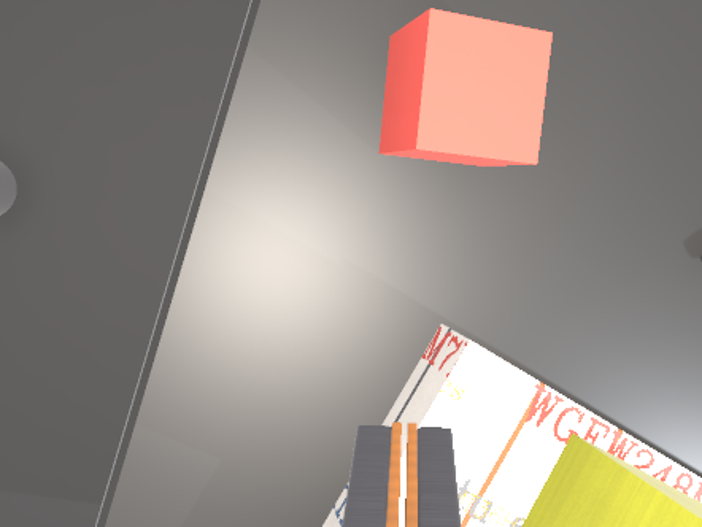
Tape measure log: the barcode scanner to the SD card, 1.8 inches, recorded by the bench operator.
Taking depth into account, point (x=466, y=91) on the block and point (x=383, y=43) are 1.5 inches apart.
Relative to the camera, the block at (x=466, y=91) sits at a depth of 6.2 inches.
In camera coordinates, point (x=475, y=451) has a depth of 7.1 inches.
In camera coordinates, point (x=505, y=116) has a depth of 6.3 inches.
